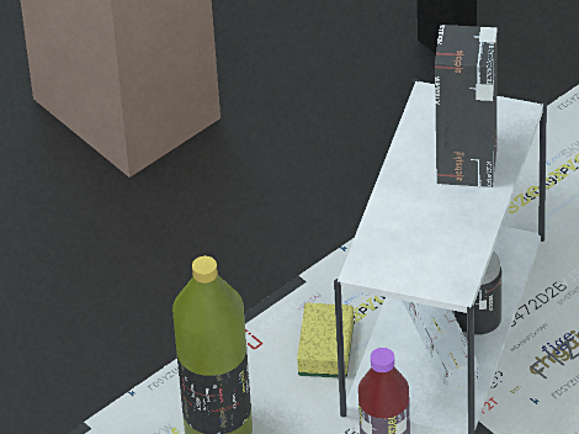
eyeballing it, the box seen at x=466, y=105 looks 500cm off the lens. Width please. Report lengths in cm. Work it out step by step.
Depth ~ 461.7 cm
Opposite edges: (435, 106), (497, 106)
Span in pixels = 497 - 435 = 62 px
Focal length ~ 3740 px
Actual span = depth * span in pixels / focal length = 461.7 * 62 / 3740 = 7.7 cm
